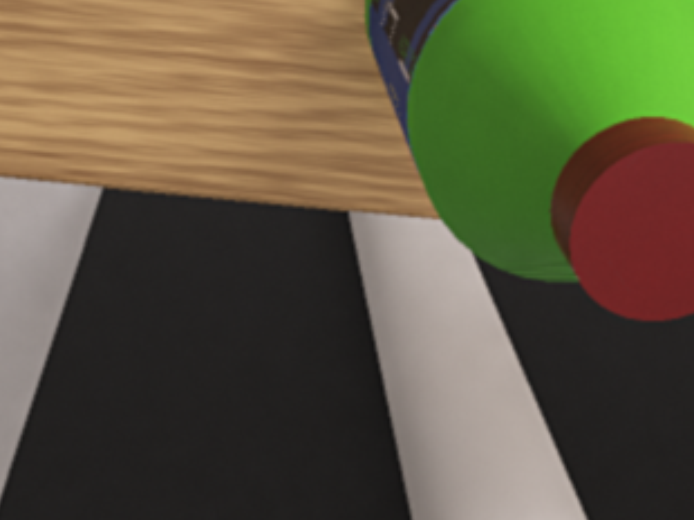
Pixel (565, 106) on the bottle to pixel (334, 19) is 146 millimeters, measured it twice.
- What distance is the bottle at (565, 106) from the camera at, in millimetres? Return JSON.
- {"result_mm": 199}
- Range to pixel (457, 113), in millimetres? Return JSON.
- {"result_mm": 216}
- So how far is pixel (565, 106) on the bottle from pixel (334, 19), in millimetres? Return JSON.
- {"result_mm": 146}
